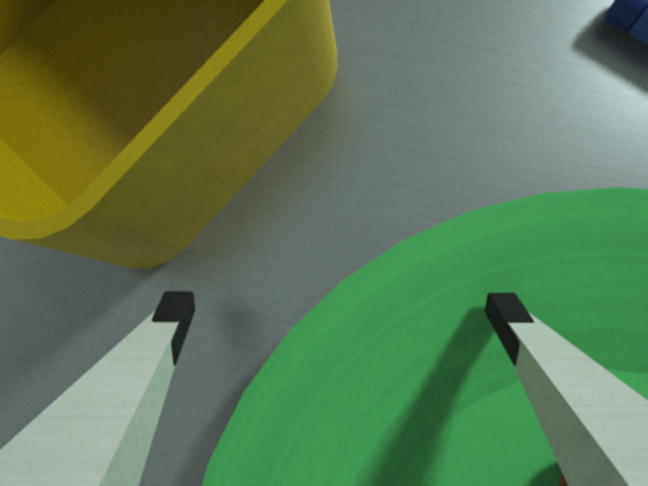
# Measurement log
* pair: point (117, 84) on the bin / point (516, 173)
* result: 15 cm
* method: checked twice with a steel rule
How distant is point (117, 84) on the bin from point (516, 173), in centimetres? 15 cm
